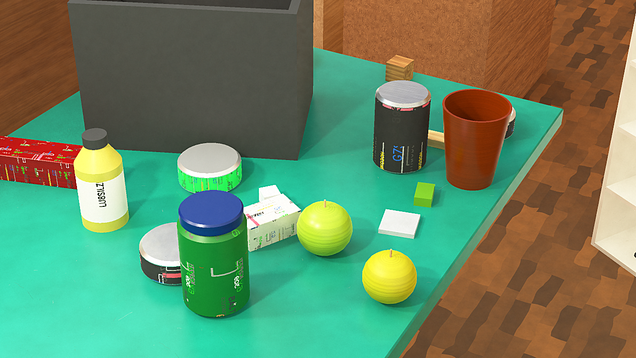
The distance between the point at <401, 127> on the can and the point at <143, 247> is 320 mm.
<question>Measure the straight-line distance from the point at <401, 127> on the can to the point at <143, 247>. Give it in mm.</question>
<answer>Using the given value, 320 mm.</answer>
